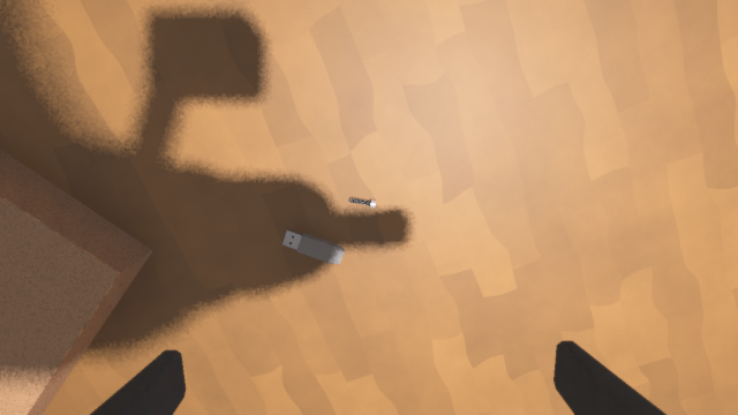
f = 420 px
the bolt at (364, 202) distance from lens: 0.298 meters
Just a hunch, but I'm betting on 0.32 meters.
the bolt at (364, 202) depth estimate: 0.298 meters
